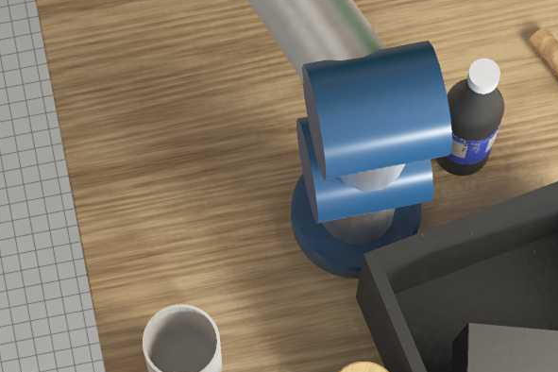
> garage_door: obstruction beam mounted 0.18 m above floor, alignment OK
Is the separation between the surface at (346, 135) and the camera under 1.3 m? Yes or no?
No.
